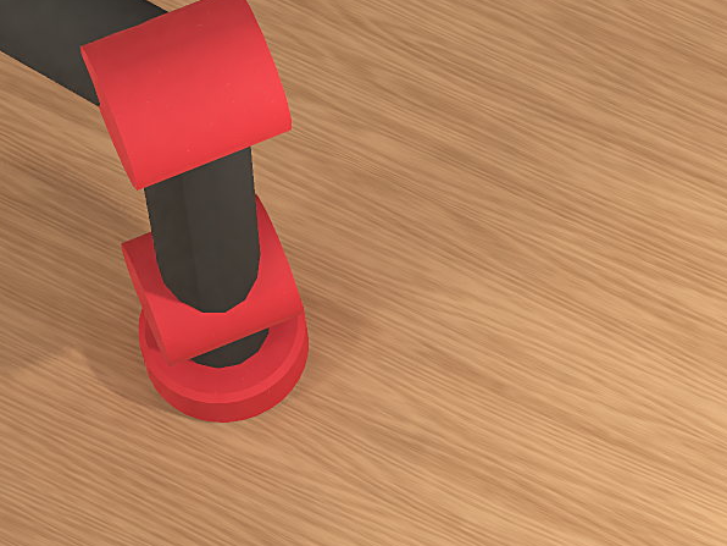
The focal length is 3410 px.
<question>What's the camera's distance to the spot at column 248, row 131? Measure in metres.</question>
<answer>1.6m</answer>
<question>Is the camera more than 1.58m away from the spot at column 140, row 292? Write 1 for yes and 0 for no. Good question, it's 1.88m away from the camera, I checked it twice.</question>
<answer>1</answer>
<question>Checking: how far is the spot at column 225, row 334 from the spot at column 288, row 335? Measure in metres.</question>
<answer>0.07m</answer>
